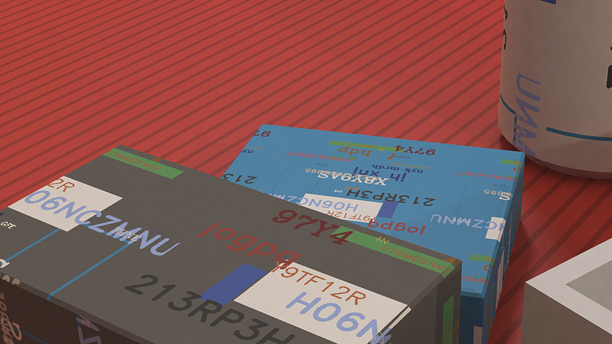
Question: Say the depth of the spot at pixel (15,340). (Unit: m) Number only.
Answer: 0.225

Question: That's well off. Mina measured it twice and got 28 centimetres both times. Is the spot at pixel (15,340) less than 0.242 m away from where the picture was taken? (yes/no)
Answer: No.

